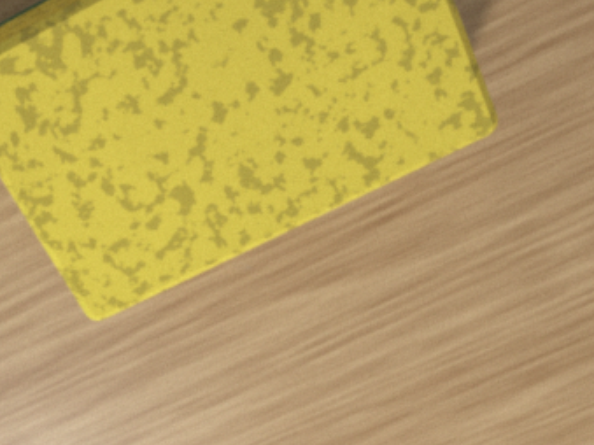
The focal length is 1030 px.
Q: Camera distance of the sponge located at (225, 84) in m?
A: 0.246
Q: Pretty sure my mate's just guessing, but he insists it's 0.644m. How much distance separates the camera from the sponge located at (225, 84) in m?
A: 0.246
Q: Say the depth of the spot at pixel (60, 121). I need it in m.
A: 0.243
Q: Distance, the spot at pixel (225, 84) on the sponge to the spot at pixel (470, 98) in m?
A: 0.059
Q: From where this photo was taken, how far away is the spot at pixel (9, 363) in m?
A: 0.304
